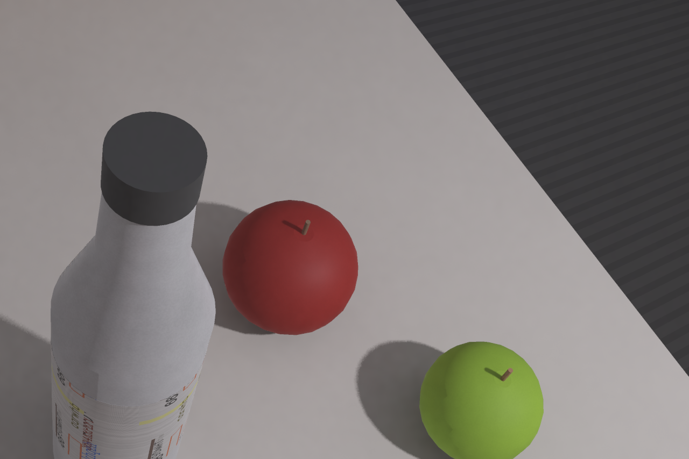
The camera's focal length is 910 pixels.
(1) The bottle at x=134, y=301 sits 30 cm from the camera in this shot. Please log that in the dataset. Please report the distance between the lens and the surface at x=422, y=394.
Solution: 47 cm
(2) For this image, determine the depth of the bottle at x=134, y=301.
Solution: 30 cm
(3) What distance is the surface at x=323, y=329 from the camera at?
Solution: 51.1 cm
